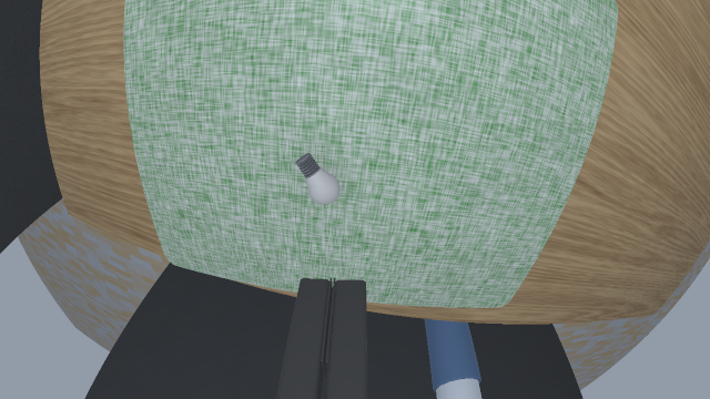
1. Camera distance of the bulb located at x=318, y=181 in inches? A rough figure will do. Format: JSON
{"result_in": 8}
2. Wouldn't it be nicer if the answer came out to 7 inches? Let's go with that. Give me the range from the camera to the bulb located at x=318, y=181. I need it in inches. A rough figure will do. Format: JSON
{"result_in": 8}
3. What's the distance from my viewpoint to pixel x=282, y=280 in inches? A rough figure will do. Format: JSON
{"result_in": 11}
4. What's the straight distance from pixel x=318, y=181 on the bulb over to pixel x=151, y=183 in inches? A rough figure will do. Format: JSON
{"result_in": 8}
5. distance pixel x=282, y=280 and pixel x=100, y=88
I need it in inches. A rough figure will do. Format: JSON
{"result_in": 12}
